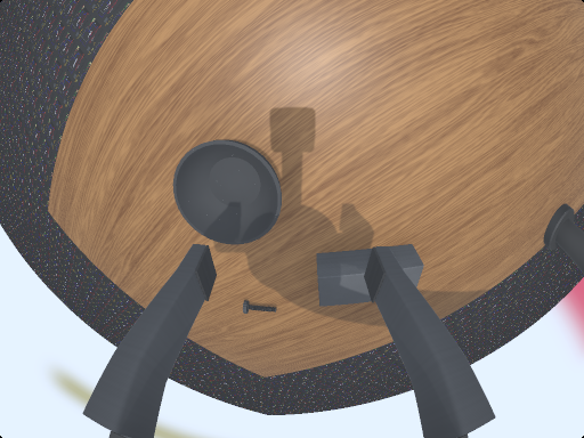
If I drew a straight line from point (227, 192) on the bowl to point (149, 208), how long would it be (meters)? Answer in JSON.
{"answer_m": 0.108}
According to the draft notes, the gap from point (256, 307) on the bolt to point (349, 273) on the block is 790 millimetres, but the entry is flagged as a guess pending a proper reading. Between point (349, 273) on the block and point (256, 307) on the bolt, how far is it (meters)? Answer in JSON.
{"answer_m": 0.149}
